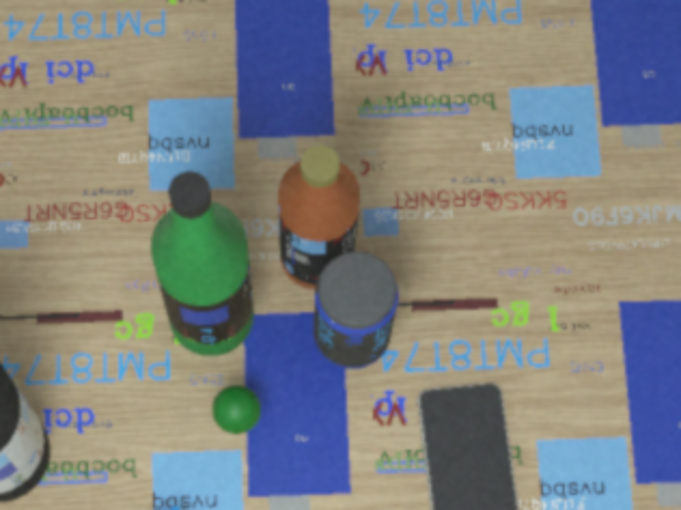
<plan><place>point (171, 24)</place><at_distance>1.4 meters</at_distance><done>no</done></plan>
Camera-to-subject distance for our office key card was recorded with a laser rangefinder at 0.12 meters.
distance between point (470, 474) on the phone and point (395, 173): 0.3 meters
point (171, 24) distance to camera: 1.5 meters
